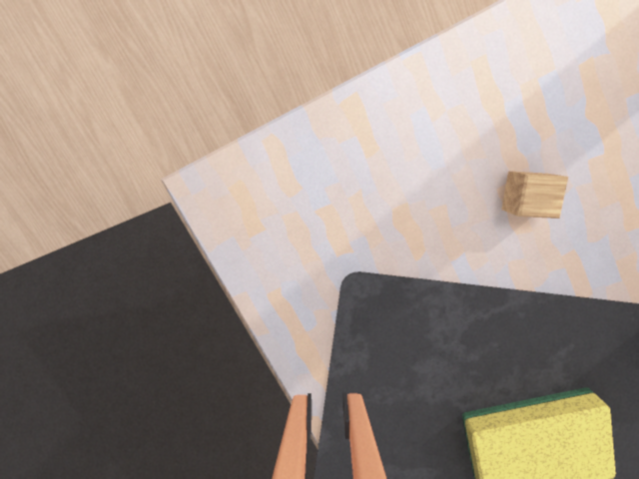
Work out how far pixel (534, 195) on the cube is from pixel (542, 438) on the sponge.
Roughly 177 mm.
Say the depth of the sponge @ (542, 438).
Roughly 282 mm.
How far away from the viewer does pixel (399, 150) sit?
Roughly 258 mm.
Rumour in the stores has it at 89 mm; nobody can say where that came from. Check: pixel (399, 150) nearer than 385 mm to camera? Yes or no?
Yes.
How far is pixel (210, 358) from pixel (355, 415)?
Roughly 864 mm.
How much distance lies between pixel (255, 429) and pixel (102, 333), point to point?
Roughly 500 mm.
